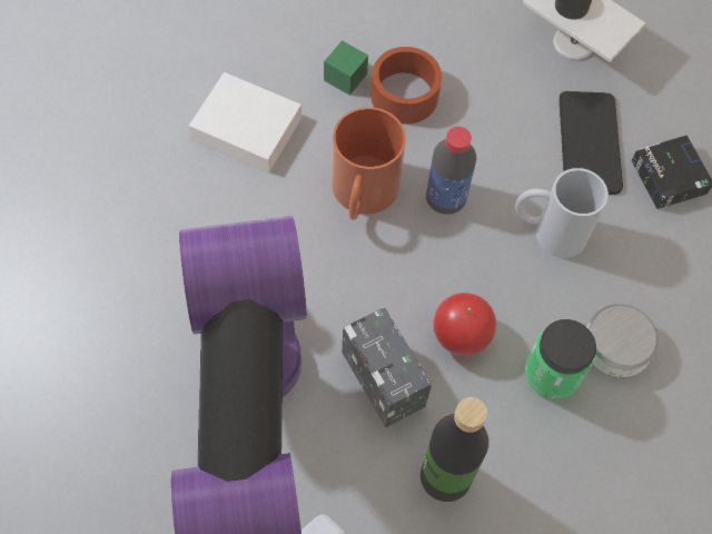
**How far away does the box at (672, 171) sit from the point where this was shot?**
1.411 meters

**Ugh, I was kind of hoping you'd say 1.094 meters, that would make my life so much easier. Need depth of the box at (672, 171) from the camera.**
1.411 meters

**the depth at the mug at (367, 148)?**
1.42 meters

